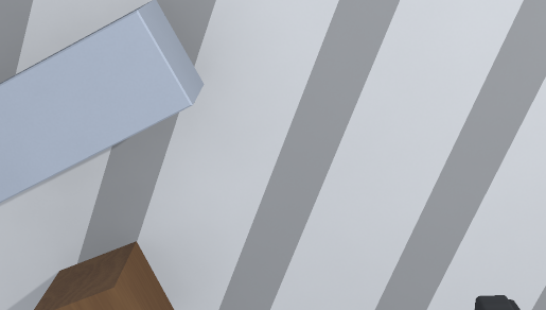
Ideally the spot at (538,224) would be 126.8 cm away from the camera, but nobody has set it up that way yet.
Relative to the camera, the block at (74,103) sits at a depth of 21.1 cm.
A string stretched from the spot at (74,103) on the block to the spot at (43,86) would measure 1 cm.
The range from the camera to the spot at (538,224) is 25 cm.
